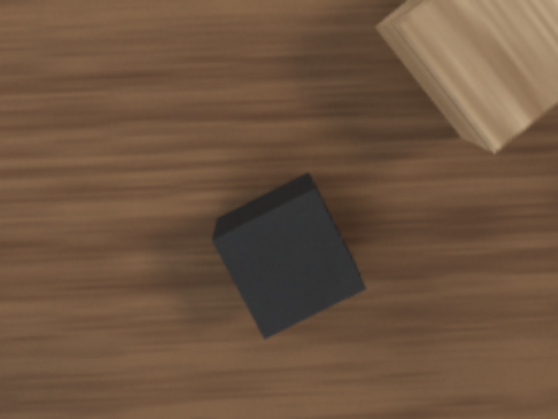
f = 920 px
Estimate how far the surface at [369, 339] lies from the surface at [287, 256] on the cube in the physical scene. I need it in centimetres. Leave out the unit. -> 4.9
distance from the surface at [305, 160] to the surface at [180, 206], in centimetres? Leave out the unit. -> 3.7
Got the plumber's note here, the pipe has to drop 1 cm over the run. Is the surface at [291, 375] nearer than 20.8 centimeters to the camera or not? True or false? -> false
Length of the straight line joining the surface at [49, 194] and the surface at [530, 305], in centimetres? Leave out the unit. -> 13.9
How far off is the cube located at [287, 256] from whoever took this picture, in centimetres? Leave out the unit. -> 22.9
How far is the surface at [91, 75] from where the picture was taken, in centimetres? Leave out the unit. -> 24.9
